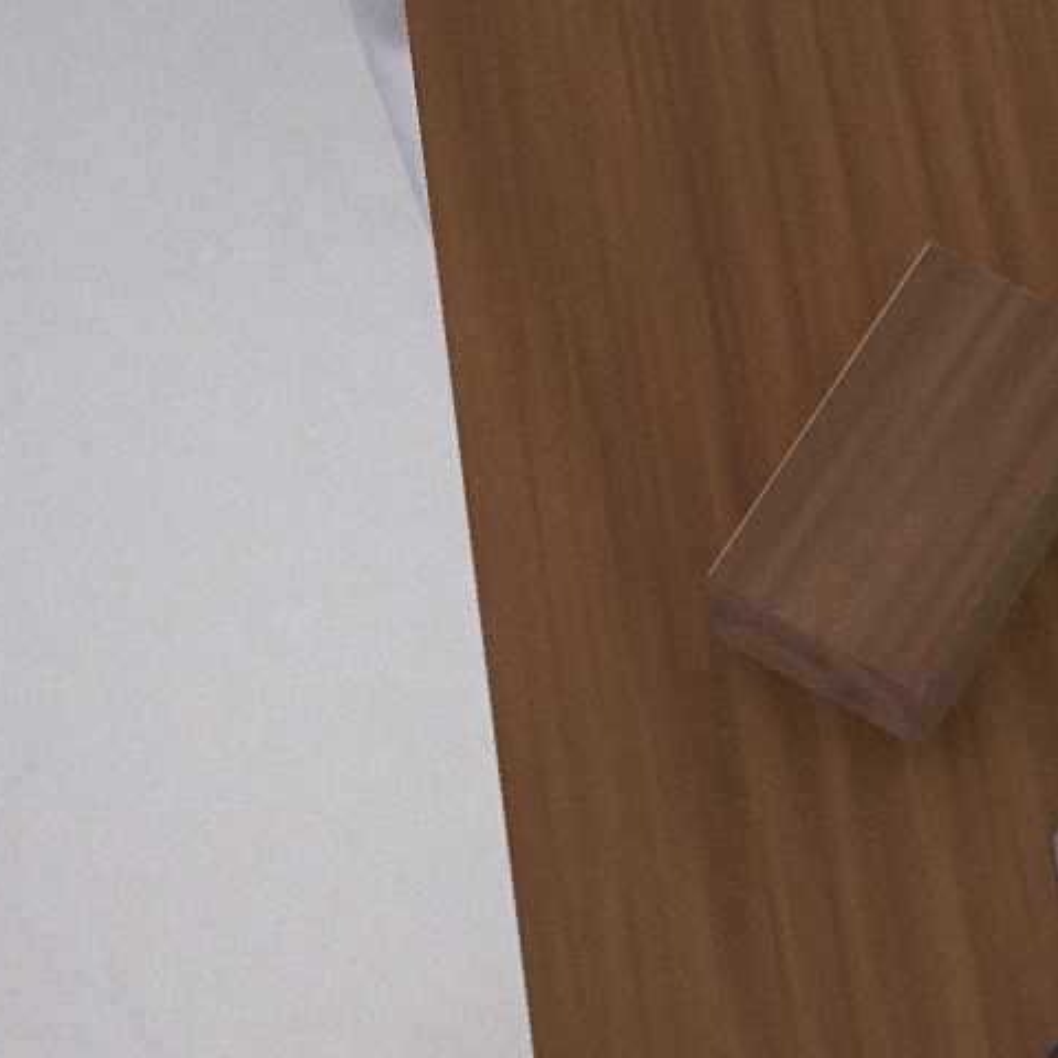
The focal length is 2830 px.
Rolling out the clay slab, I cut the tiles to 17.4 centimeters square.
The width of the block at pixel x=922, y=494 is 3.5 centimeters.
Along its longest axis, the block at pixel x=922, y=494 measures 5.9 centimeters.
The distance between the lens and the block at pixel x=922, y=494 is 35.9 centimeters.
